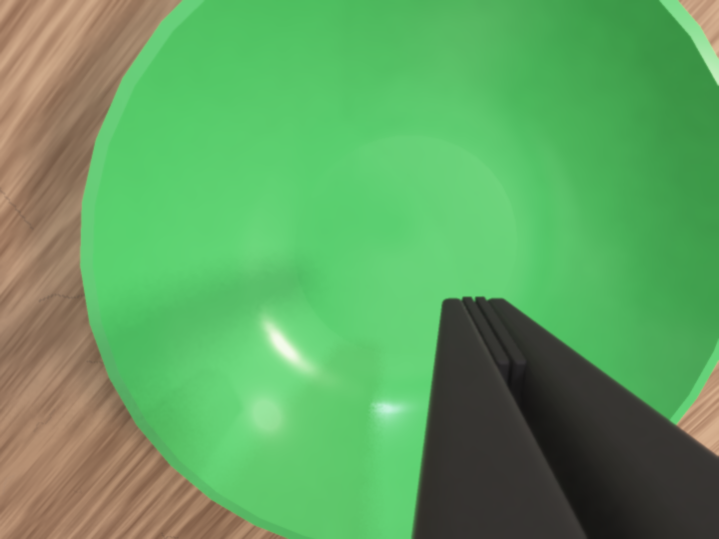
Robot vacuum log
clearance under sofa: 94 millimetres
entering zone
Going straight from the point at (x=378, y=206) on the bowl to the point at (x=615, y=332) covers 89 millimetres.
